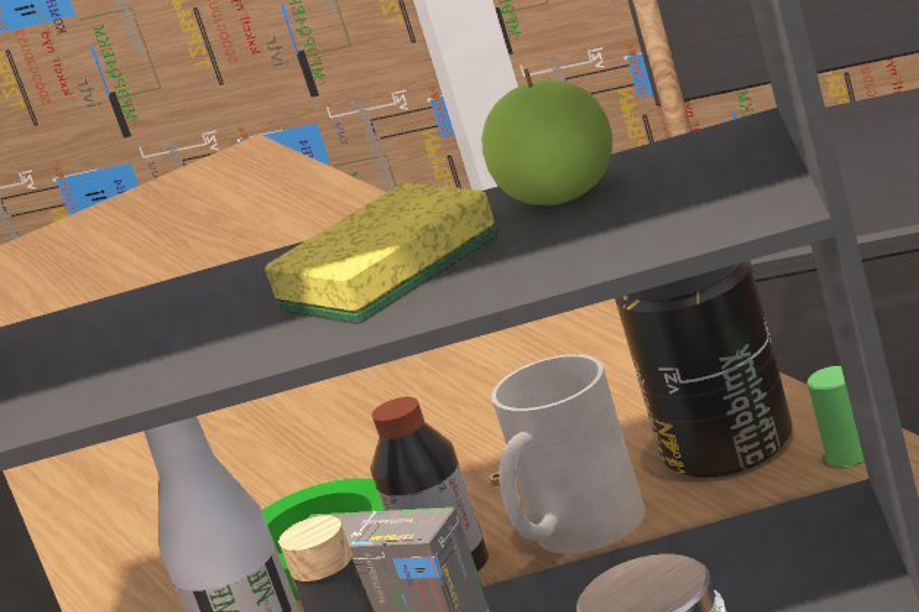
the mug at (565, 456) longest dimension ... 12 centimetres
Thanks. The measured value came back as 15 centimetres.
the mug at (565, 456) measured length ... 15 centimetres
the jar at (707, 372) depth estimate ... 190 centimetres
